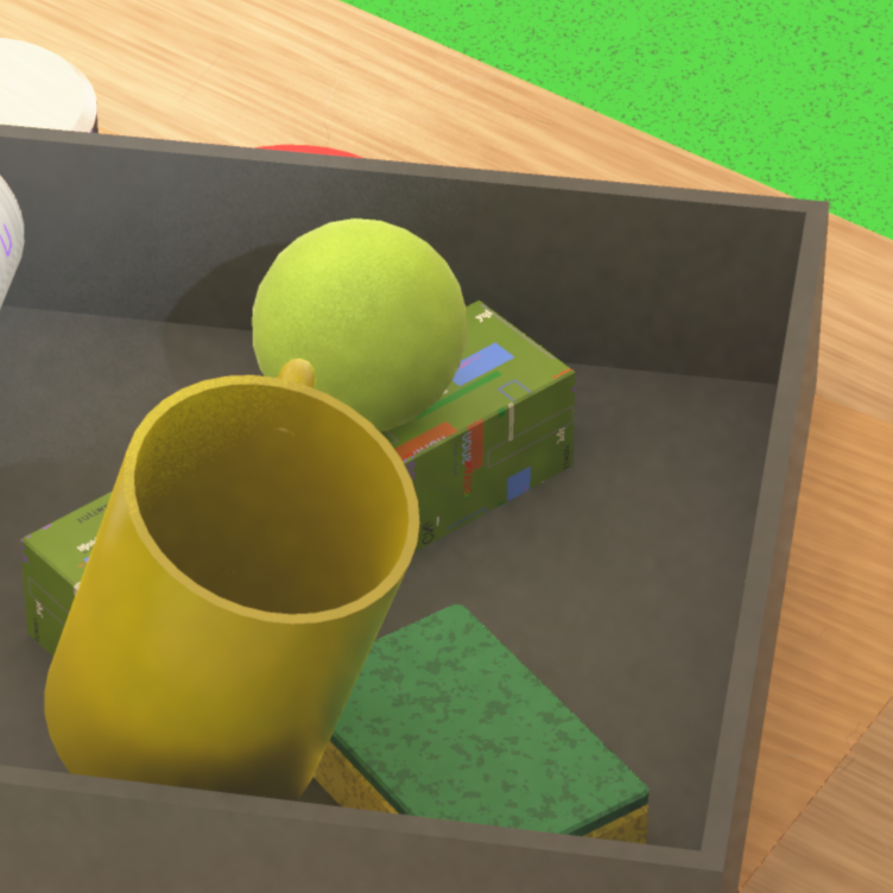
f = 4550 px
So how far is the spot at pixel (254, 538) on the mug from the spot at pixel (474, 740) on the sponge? 0.09 metres
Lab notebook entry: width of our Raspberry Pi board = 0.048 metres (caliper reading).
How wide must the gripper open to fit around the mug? 0.08 metres
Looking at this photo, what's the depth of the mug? 1.32 metres
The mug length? 0.12 metres
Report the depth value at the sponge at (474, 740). 1.33 metres
